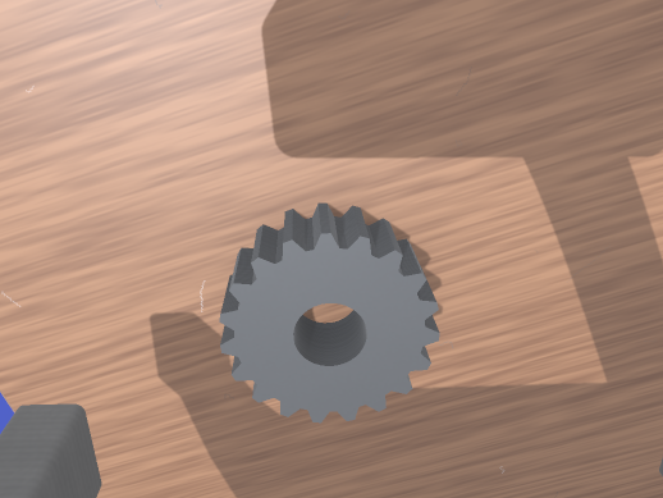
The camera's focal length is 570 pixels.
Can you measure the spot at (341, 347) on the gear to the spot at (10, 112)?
About 7.4 cm.
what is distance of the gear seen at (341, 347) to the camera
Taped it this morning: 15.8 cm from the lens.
15.8 cm.
